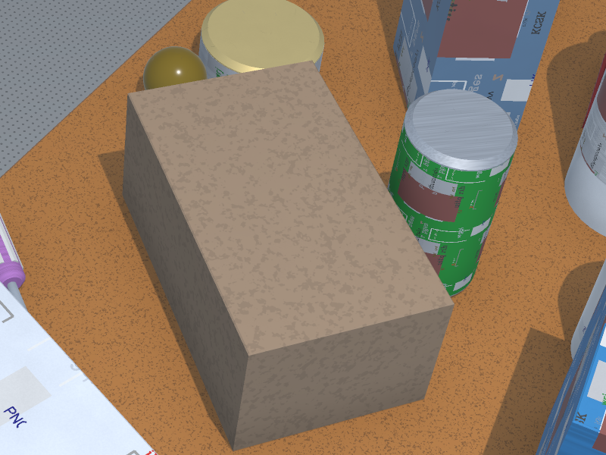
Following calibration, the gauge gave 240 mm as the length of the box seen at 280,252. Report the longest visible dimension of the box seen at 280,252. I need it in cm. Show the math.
Physical span ≈ 24.0 cm (your figure)
There's nothing to calculate: the length is 24.0 cm.
